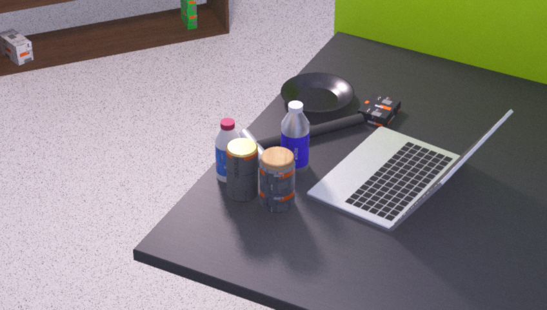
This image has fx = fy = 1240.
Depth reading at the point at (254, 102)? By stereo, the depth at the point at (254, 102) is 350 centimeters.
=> 350 centimeters
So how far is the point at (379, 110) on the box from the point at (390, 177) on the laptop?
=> 19 centimeters
